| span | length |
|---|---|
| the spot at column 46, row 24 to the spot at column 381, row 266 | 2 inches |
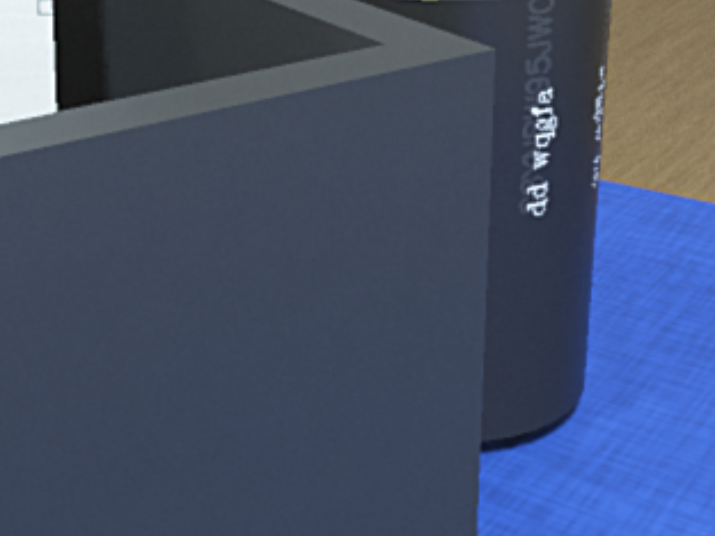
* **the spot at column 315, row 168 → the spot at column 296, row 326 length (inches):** 0.7
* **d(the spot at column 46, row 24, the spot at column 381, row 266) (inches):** 2
